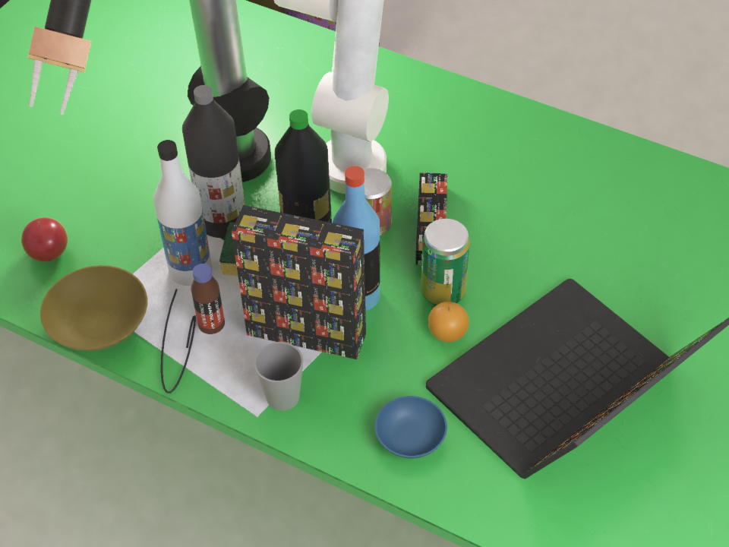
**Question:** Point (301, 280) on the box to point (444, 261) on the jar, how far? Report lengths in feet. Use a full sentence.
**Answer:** The 3D distance between point (301, 280) on the box and point (444, 261) on the jar comes to 0.8 feet.

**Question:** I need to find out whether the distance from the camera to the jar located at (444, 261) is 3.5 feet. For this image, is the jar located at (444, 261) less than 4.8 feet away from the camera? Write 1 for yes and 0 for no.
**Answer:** 0

